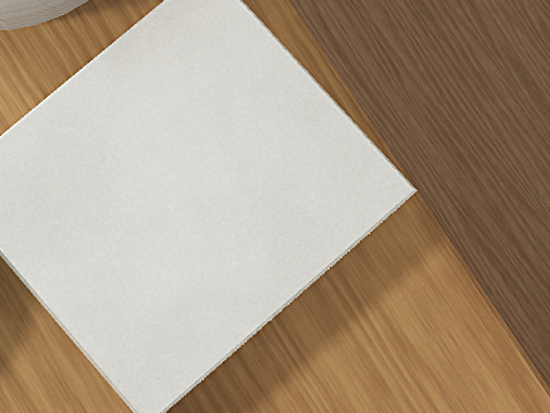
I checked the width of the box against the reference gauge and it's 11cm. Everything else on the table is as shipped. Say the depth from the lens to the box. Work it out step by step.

True span = 11.0 cm (as stated)
Opposite edges: (44, 307), (308, 74)
Span in pixels = sqrt((308 - 44)**2 + (307 - 74)**2) = 352 px
Focal length ~ 1460 px
Distance = focal length * true span / span in pixels = 1460 * 11.0 / 352 = 45.6 cm
